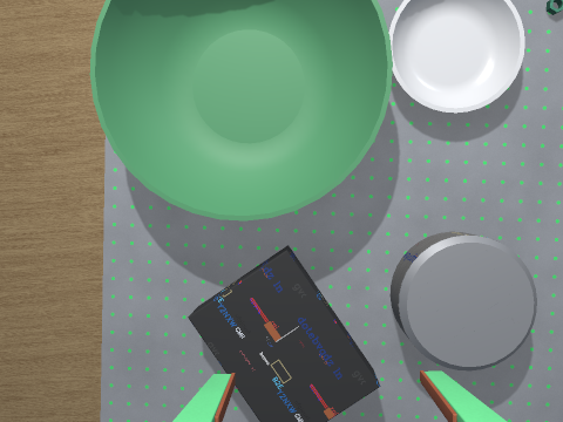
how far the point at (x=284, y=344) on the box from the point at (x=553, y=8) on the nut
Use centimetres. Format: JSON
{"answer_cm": 28.1}

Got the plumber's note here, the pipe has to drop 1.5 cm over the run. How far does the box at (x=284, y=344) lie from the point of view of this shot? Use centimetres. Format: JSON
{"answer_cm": 27.5}

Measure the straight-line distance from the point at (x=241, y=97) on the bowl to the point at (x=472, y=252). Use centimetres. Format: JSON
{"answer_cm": 18}

